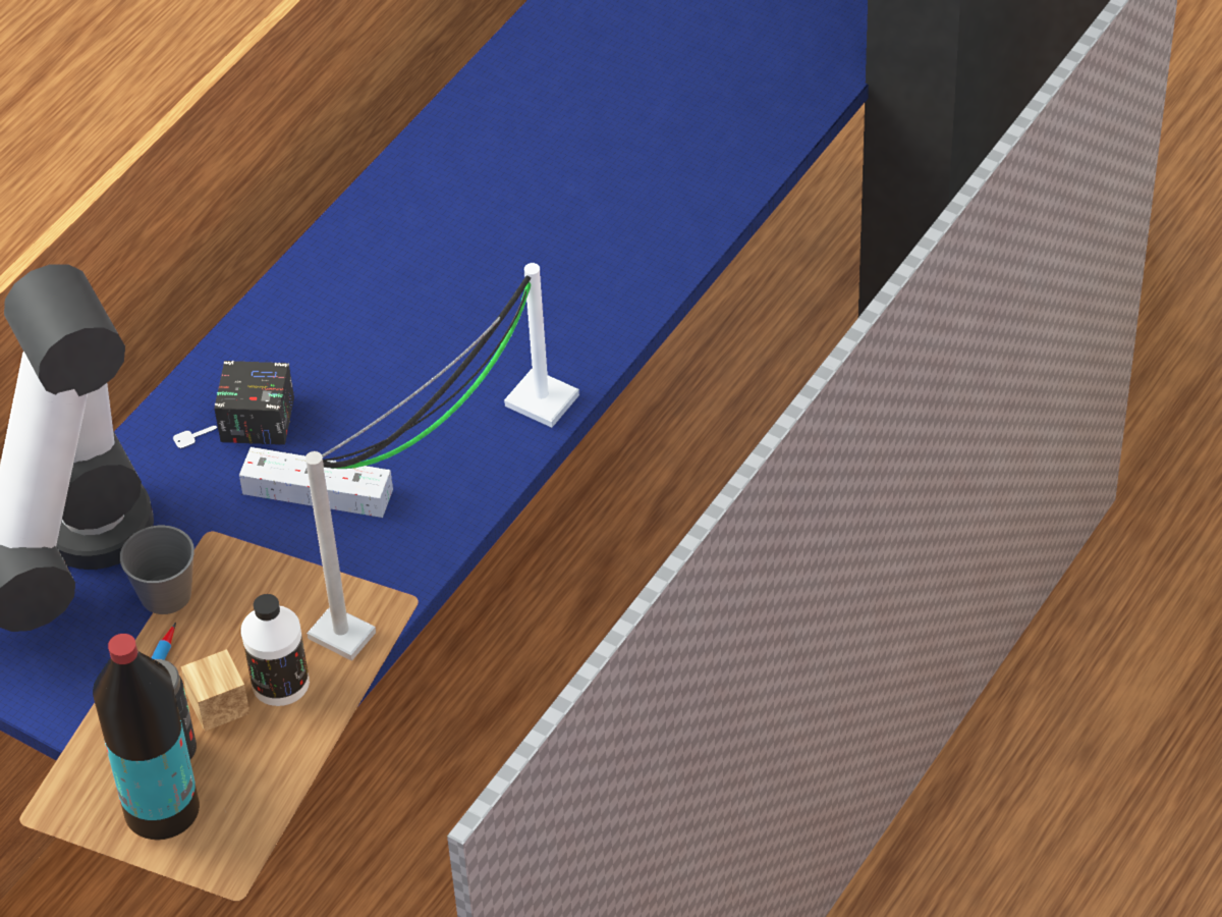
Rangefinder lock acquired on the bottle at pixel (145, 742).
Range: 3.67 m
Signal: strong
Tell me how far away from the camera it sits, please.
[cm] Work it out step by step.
Distance ≈ 367.0 cm, as given
There's nothing to calculate: the depth is 367.0 cm.
